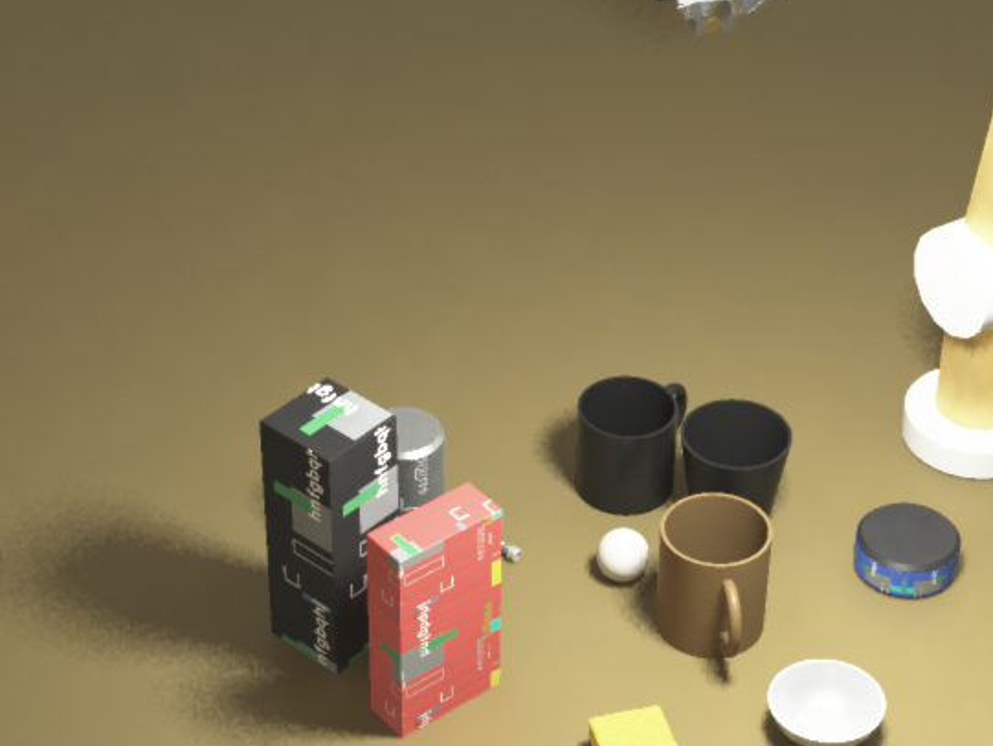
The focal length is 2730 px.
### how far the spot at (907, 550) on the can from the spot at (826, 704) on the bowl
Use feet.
Roughly 0.5 feet in a straight line.

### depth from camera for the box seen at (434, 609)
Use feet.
About 6.6 feet from the camera.

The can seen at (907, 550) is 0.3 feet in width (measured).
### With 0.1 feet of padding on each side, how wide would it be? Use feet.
Going by the figure you gave, it's 0.5 feet.

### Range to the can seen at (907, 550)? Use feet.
It's 7.8 feet away.

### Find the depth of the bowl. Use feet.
Depth: 7.5 feet.

